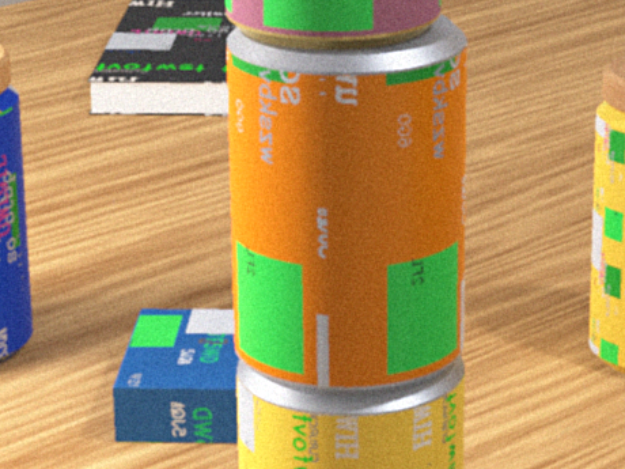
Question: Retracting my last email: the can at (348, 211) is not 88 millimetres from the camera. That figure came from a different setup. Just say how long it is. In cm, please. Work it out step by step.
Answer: Distance from the camera ≈ 70.4 cm
Endpoints: (346, 49), (356, 394)
Size in the image = √((356 - 346)² + (394 - 49)²) = 345 px
Focal length ≈ 2330 px
Actual size = distance from the camera · size in the image / focal length = 70.4 · 345 / 2330 = 10.4 cm
